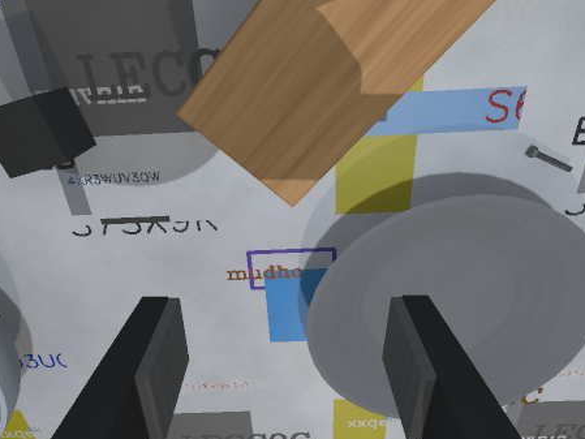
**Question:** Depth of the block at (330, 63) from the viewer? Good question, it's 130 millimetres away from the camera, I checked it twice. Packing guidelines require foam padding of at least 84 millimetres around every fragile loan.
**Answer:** You said it's 130 millimetres.

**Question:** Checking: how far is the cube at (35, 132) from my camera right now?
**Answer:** Depth: 146 millimetres.

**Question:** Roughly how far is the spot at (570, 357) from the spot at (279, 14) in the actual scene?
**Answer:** It comes to 228 millimetres.

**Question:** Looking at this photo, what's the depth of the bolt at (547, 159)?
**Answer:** Depth: 178 millimetres.

